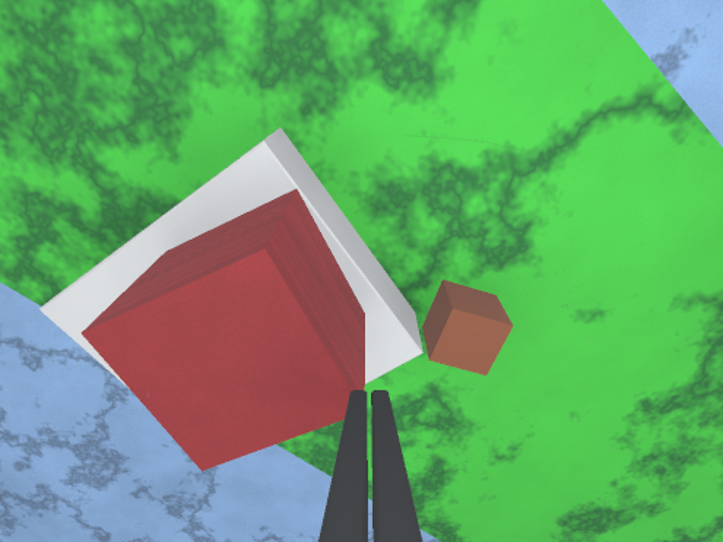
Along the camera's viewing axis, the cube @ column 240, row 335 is 11.7 cm out.
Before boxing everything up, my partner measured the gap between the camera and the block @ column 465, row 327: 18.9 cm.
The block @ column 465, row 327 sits 18.9 cm from the camera.
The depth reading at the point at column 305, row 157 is 18.7 cm.
